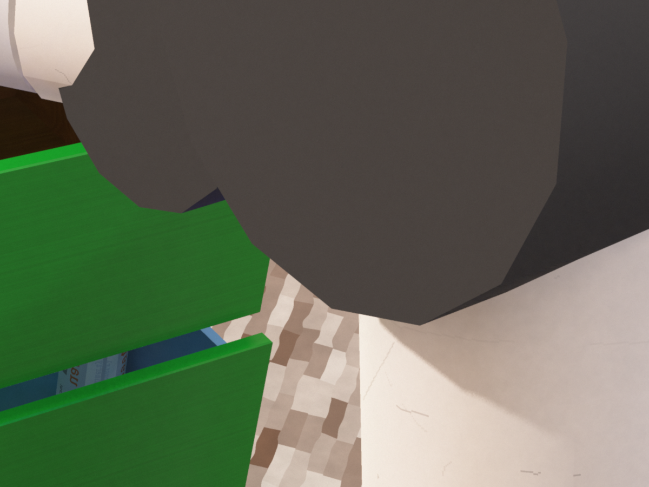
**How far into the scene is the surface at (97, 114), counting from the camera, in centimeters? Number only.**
61

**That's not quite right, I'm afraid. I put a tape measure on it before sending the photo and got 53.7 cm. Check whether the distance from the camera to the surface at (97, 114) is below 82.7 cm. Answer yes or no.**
Yes

